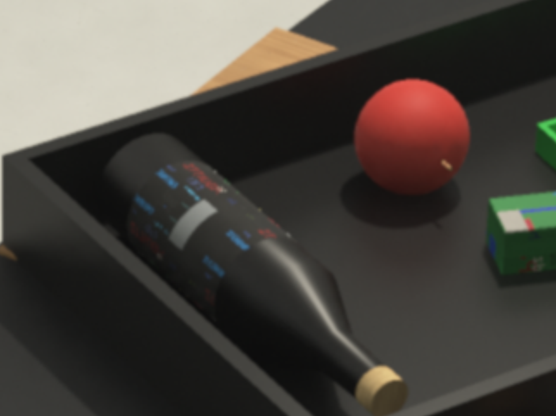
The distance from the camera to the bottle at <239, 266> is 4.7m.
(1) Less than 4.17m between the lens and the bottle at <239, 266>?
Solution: no
